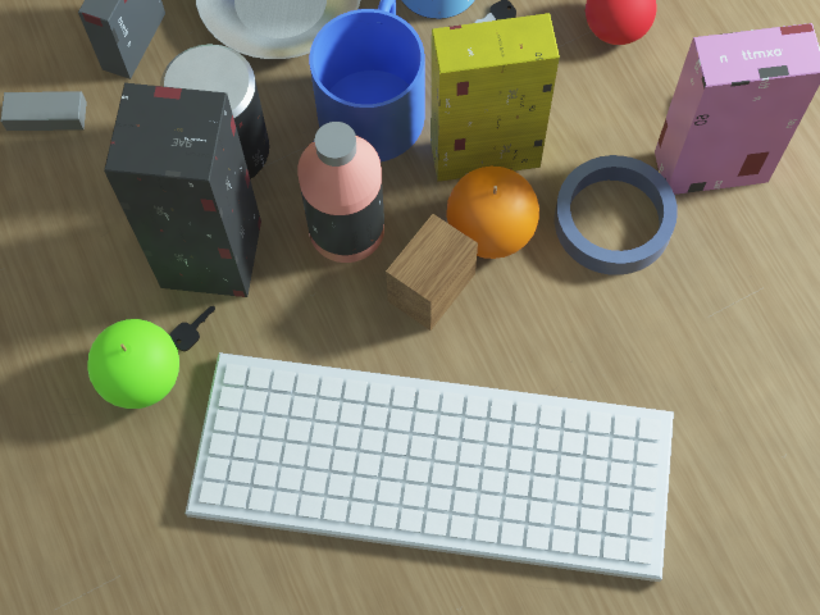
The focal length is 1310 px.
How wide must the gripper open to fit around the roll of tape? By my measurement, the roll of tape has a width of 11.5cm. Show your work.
True span = 11.5 cm (from the question)
There's nothing to calculate: the width is 11.5 cm.
